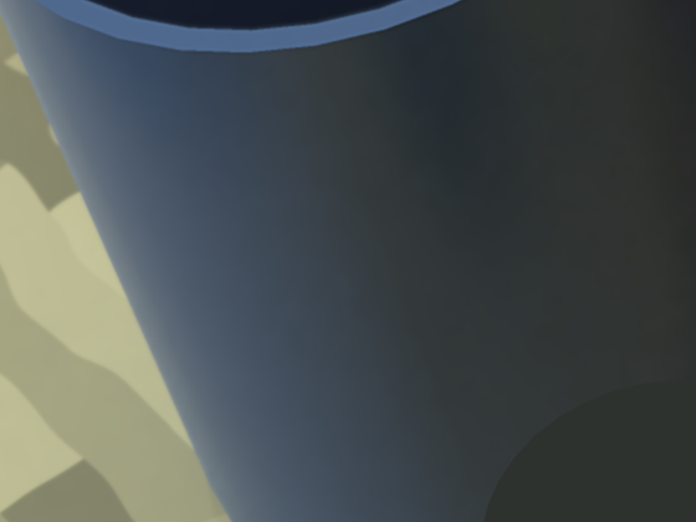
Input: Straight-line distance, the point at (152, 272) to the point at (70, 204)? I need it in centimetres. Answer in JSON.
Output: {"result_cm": 9.4}
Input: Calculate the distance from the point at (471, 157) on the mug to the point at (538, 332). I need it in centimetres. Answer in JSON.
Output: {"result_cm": 3.1}
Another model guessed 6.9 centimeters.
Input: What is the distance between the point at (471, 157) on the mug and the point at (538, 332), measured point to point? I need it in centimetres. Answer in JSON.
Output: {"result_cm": 3.1}
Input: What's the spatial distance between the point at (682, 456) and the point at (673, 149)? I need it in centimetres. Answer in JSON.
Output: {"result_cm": 11.3}
